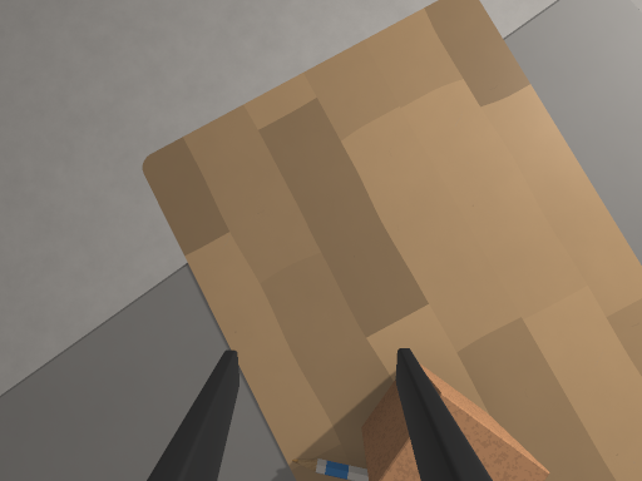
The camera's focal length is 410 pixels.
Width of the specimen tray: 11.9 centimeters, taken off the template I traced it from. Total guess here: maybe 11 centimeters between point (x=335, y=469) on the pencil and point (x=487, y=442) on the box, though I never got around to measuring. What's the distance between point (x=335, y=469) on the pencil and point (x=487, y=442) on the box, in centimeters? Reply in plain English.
Around 12.6 centimeters.
